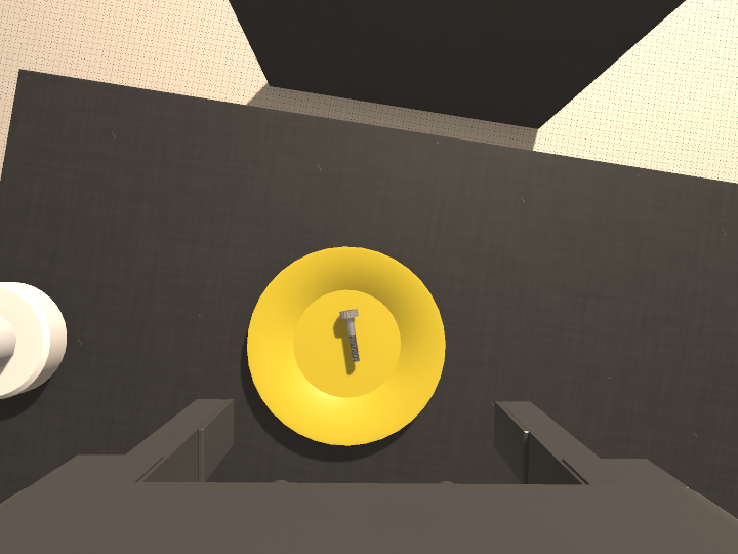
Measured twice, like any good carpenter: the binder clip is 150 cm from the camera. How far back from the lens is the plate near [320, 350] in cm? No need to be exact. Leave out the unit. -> 32
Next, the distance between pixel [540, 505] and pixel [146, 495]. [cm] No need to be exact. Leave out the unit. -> 7
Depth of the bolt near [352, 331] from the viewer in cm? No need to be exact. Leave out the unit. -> 31
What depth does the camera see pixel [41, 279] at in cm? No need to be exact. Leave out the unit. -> 32
